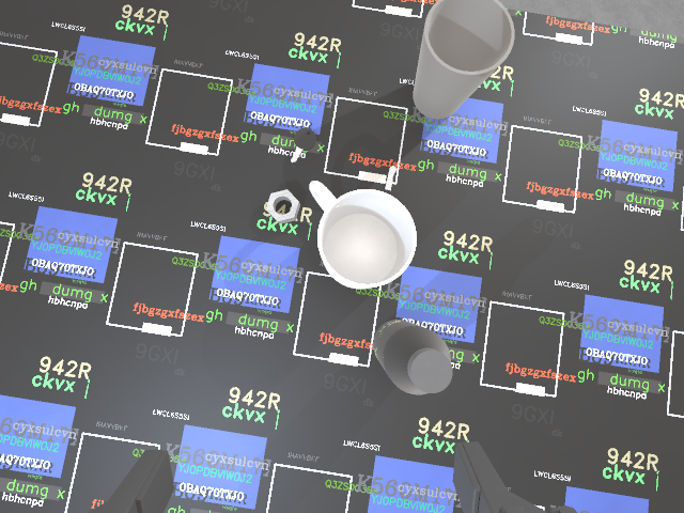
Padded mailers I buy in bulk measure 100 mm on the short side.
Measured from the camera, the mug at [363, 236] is 435 mm away.
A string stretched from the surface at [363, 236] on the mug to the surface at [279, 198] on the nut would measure 103 mm.
